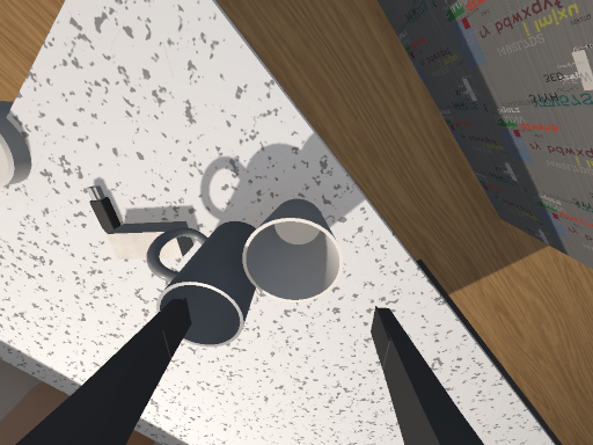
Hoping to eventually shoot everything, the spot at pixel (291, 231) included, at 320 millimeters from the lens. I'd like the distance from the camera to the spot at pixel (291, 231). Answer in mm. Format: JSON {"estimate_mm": 276}
